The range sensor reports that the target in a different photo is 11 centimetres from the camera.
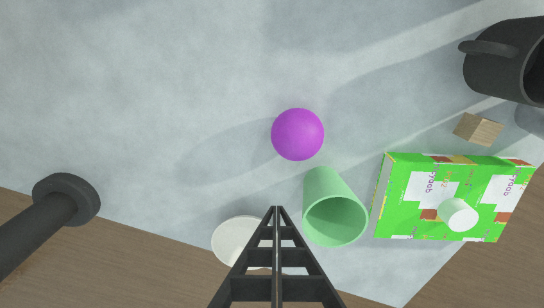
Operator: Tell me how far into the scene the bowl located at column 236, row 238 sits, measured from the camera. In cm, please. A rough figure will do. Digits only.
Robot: 42
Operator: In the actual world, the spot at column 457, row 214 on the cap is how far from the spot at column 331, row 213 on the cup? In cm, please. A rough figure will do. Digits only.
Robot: 16
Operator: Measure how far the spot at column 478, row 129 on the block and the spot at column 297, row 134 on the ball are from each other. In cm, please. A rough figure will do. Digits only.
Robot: 23
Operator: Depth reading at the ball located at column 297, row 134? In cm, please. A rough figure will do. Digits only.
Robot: 28
